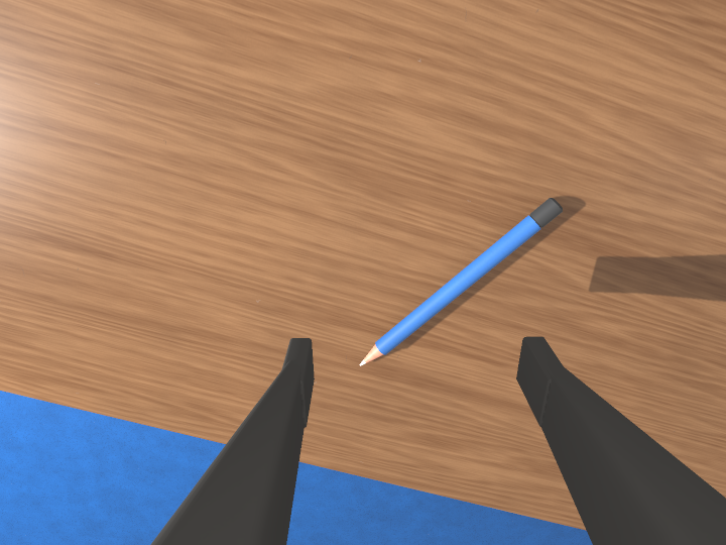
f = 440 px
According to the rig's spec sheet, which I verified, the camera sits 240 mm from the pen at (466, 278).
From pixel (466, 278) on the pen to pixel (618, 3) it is 143 mm.
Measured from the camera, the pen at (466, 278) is 240 mm away.
